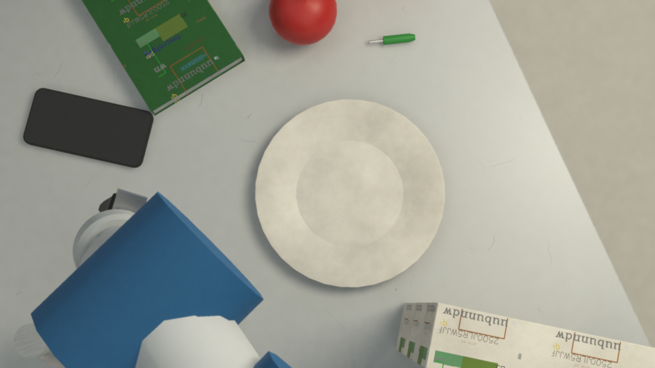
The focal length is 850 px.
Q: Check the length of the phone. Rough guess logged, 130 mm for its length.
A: 146 mm
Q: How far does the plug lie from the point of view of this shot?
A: 1021 mm
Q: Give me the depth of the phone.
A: 1006 mm
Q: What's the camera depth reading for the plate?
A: 1001 mm
